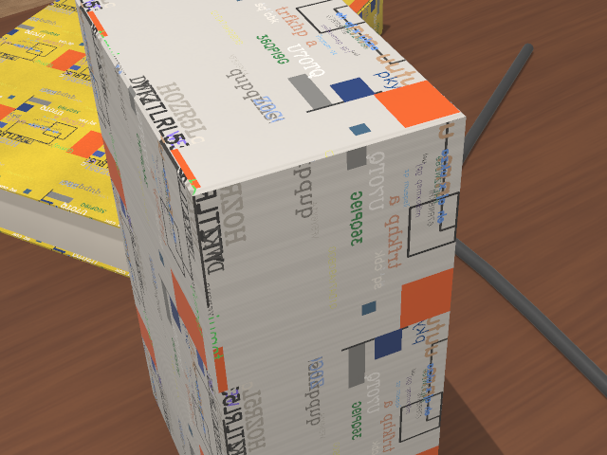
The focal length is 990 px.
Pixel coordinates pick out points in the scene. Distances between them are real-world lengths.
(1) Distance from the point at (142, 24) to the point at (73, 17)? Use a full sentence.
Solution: Measured point to point, the point at (73, 17) and the point at (142, 24) are 12.4in apart.
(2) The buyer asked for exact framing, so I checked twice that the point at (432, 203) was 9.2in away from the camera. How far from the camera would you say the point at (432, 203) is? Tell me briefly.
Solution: The depth of the point at (432, 203) is 9.2in.
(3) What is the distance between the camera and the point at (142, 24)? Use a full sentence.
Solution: The distance from the camera to the point at (142, 24) is 10.2in.
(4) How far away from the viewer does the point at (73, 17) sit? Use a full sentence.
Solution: The z-distance from the camera to the point at (73, 17) is 21.9in.
